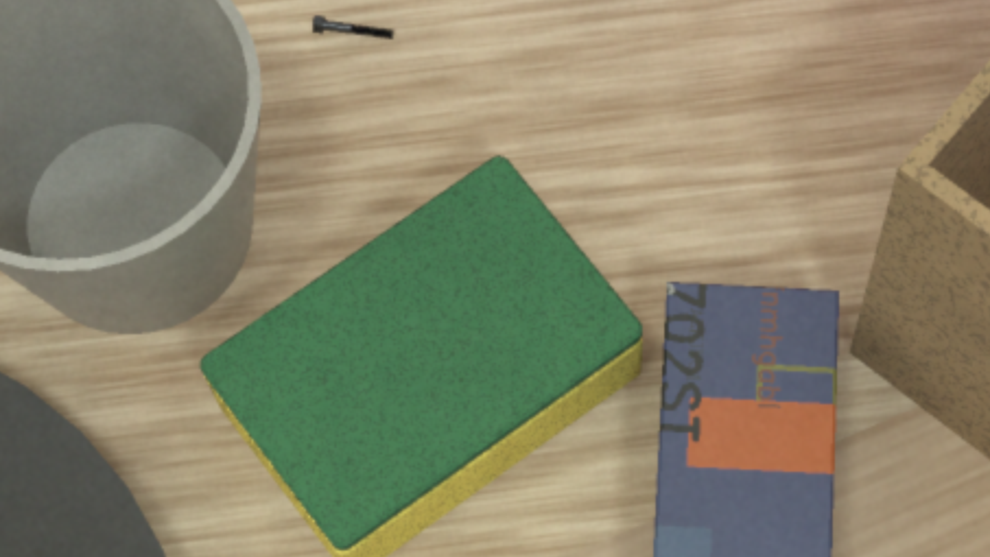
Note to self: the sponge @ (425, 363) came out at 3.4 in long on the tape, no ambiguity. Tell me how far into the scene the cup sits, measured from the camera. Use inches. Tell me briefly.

The distance between the lens and the cup is 23.2 in.

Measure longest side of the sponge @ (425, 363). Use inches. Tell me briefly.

The span of the sponge @ (425, 363) along its longest direction is 3.4 in.

